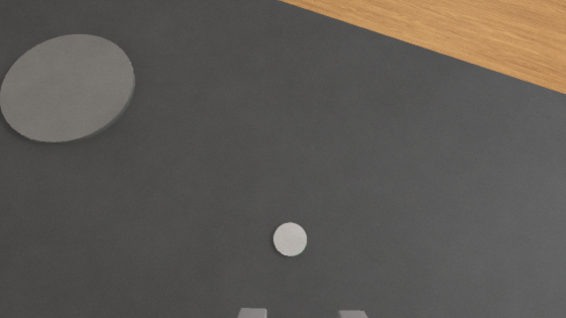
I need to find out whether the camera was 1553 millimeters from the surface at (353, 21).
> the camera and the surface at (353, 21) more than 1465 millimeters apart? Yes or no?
No.
